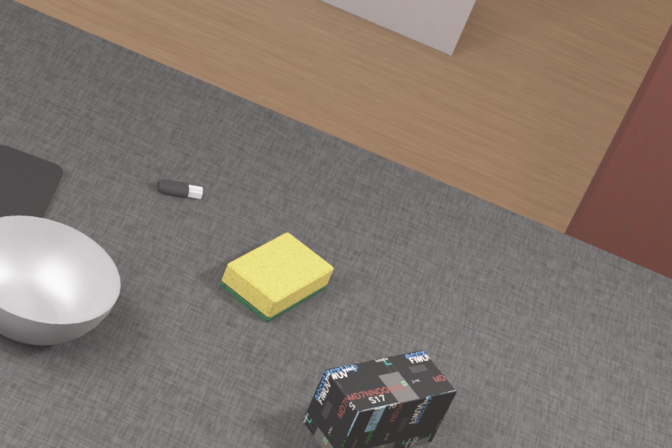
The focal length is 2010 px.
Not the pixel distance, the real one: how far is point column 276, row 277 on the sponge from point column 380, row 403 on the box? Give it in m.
0.22 meters
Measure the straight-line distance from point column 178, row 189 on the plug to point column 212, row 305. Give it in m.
0.17 meters
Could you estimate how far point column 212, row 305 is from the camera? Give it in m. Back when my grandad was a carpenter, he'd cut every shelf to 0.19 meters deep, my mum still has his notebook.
1.95 meters
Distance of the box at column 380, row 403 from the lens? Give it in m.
1.81 meters
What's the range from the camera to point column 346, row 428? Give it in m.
1.81 meters
